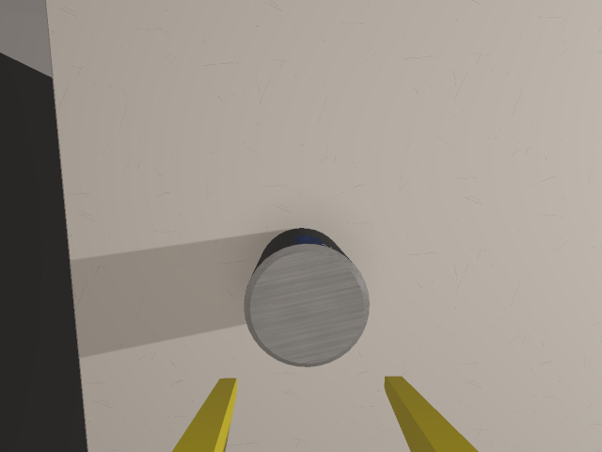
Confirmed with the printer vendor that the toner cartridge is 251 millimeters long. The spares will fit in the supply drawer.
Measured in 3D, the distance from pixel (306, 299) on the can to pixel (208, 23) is 240 millimeters.
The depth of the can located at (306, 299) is 218 millimeters.
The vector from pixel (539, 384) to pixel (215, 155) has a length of 352 millimeters.
